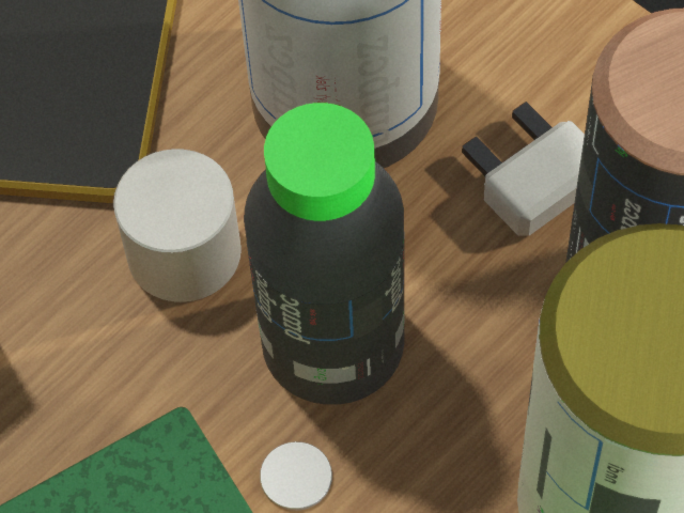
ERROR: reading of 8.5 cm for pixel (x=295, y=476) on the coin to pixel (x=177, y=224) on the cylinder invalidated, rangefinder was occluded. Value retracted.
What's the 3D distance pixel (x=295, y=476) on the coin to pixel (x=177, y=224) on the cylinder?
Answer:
8.7 cm
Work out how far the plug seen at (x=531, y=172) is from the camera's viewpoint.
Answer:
65.7 cm
